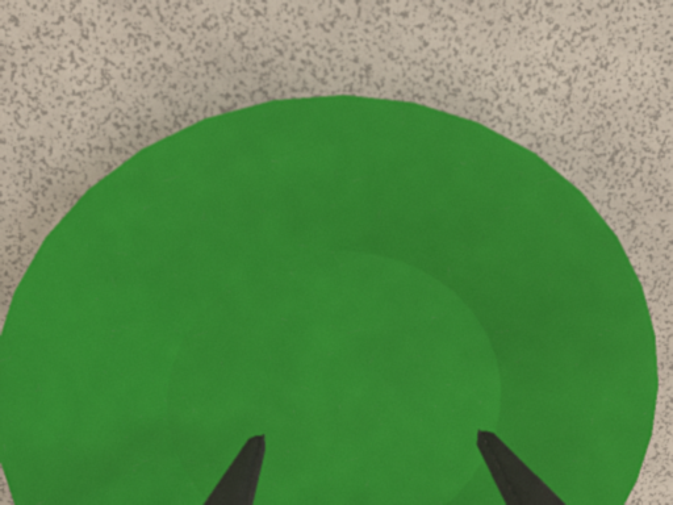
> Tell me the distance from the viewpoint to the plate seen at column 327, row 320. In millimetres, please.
131
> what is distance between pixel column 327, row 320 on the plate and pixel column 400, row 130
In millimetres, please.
66
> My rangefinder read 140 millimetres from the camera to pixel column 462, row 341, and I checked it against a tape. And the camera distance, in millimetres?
140
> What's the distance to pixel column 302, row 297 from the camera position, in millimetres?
133
